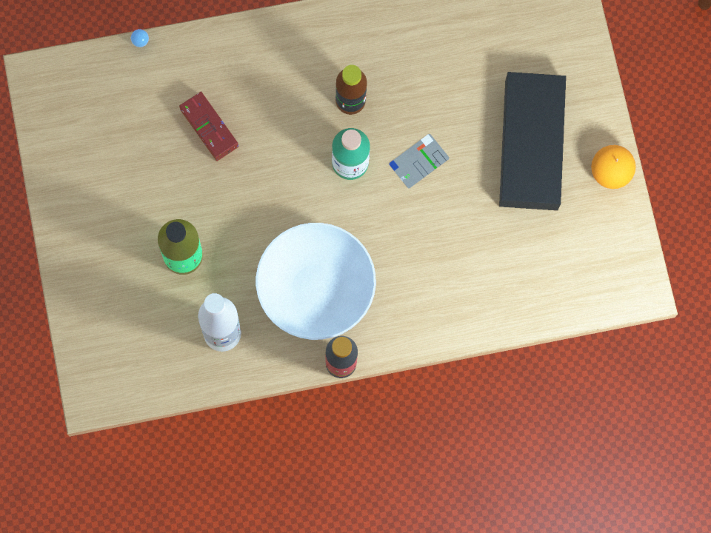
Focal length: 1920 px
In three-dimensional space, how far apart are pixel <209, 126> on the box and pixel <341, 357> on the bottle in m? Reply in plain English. 0.47 meters or so.
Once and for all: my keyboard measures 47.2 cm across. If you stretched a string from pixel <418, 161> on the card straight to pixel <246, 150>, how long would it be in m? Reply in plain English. Roughly 0.28 meters.
